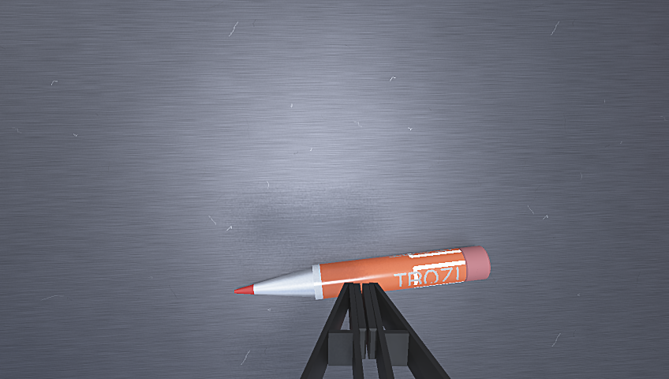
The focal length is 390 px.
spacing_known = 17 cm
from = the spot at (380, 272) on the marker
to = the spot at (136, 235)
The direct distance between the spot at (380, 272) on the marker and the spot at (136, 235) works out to 17 cm.
